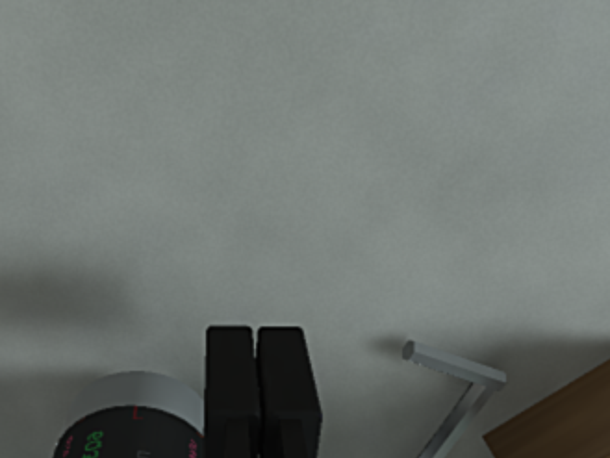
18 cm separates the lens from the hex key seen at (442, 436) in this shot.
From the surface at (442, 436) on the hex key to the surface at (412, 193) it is 8 cm.
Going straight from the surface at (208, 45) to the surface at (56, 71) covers 3 cm.
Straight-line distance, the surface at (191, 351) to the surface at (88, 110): 7 cm.
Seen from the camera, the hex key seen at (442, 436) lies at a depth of 18 cm.
